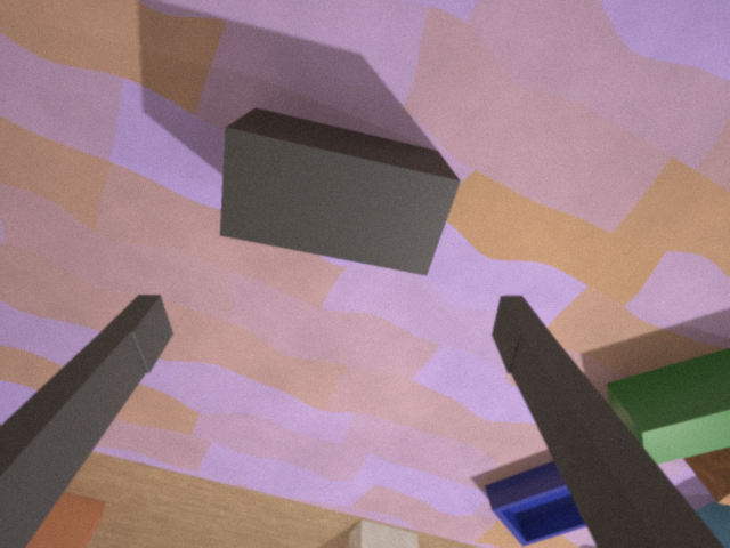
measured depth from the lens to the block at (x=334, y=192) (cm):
18
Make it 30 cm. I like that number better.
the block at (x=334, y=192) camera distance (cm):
18
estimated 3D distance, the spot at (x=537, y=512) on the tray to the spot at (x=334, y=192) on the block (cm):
41
